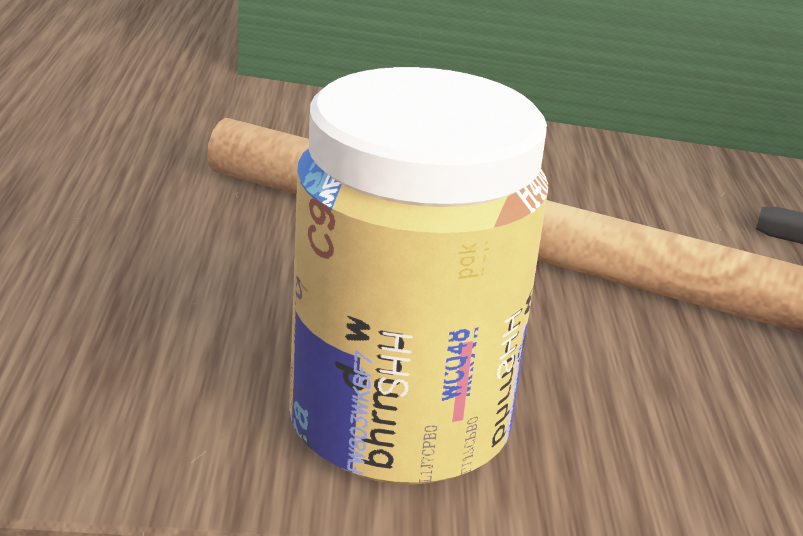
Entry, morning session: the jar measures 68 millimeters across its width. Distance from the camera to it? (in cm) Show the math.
Actual size = 6.8 cm, as given
Opposite edges: (294, 267), (532, 284)
Size in pixels = √((532 - 294)² + (284 - 267)²) = 239 px
Focal length ≈ 1170 px
Depth = focal length · actual size / size in pixels = 1170 · 6.8 / 239 = 33.3 cm
